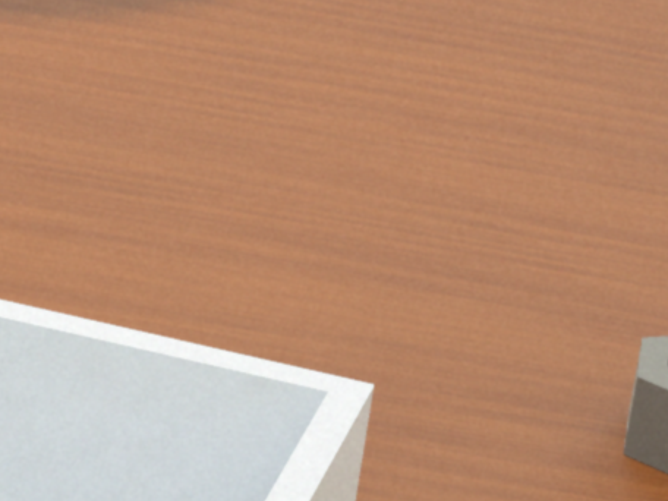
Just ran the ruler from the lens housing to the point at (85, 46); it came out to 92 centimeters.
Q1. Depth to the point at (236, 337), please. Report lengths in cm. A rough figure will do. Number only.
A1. 82

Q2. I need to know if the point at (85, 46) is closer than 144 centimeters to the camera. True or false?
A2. True.

